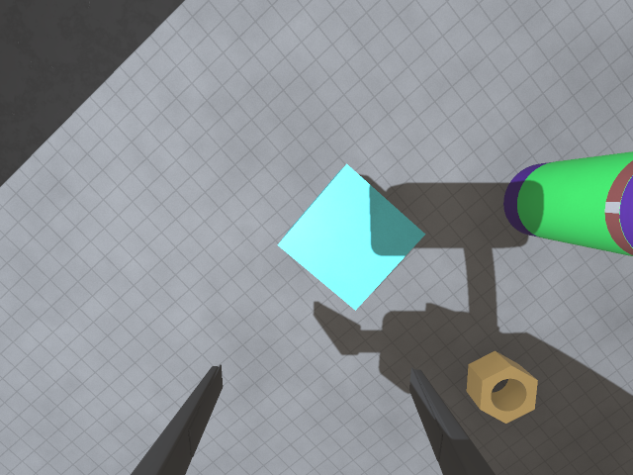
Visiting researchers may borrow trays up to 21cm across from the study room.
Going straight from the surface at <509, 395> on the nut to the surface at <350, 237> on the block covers 18.3cm.
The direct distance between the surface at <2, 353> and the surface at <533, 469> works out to 42.4cm.
